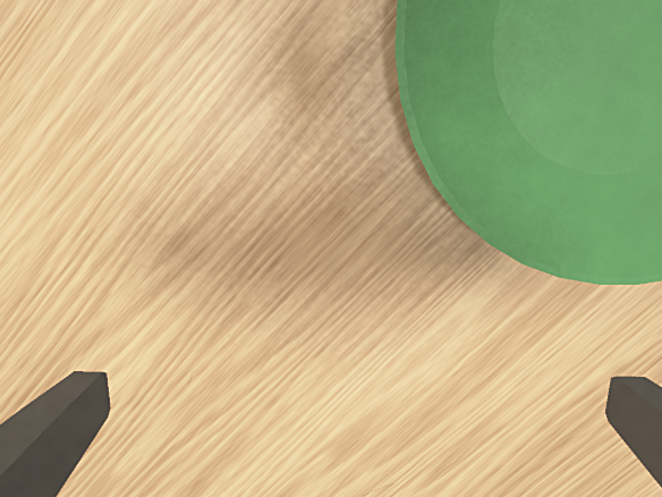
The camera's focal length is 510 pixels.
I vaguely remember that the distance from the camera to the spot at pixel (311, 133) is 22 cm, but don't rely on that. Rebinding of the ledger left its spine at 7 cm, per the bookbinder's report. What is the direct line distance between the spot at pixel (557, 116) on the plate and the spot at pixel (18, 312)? 23.5 cm
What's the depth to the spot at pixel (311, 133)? 20 cm
